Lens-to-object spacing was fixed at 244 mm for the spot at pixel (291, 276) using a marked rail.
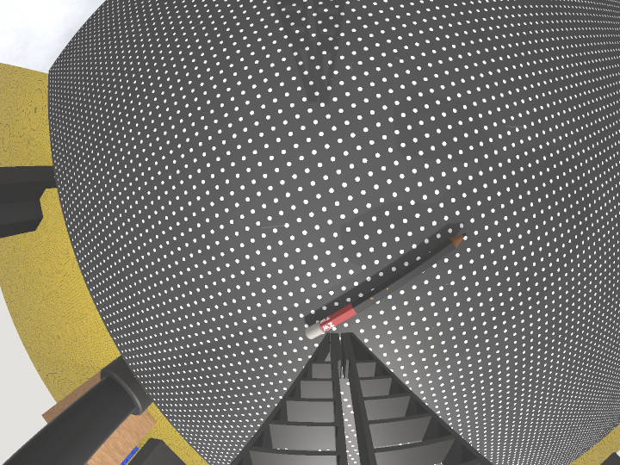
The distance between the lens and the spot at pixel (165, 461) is 1394 mm.
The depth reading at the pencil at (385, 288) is 220 mm.
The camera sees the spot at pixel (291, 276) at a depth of 244 mm.
